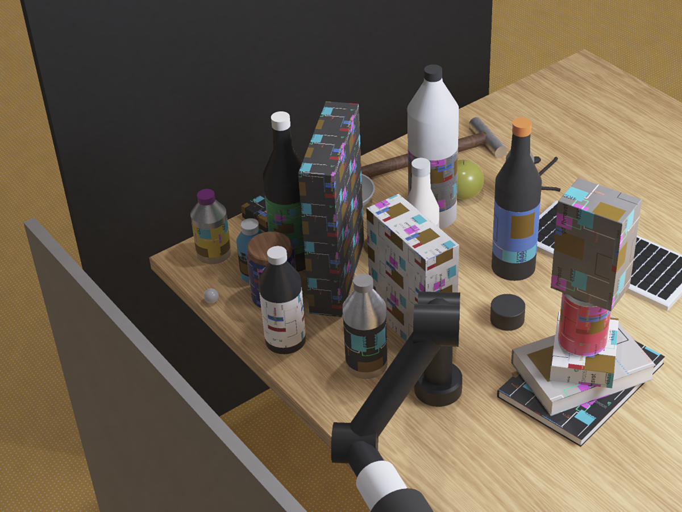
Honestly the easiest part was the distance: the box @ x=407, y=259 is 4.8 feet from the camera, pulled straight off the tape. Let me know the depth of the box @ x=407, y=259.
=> 4.8 feet.
